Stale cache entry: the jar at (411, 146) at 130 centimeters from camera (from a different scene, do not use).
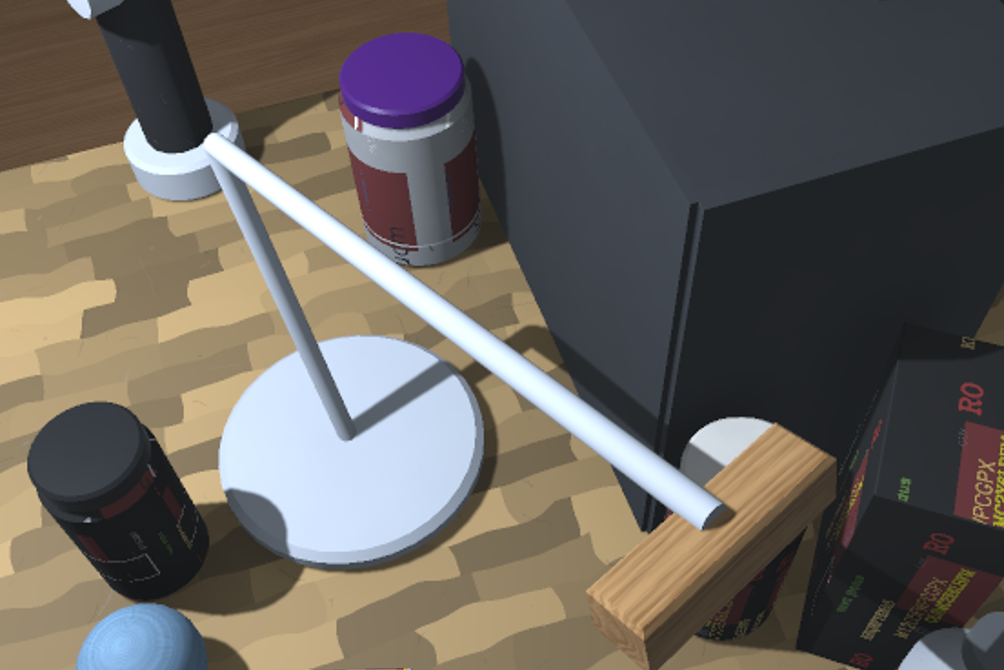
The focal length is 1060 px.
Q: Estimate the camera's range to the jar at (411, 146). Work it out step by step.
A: Actual size: about 8.1 cm
Edges: (352, 161), (473, 137)
Apparent size = sqrt((473 - 352)^2 + (161 - 137)^2) = 123 px
Distance from the camera = focal length * actual size / apparent size = 1060 * 8.1 / 123 = 69.8 cm
